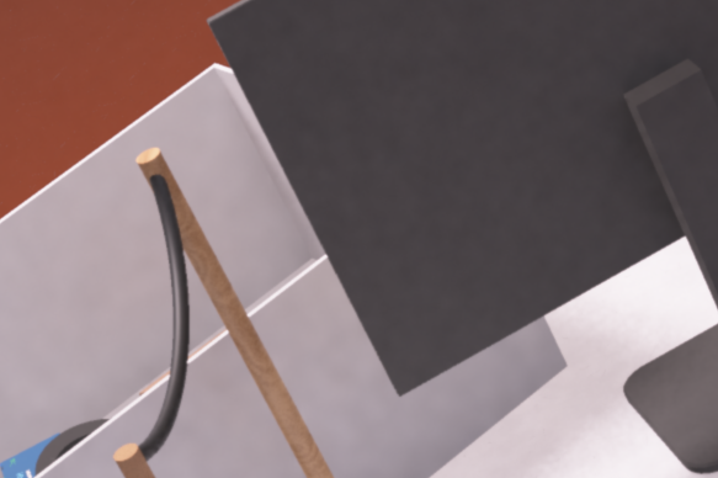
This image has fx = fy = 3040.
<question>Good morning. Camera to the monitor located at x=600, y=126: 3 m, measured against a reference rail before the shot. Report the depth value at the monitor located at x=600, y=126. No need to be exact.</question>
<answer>3 m</answer>
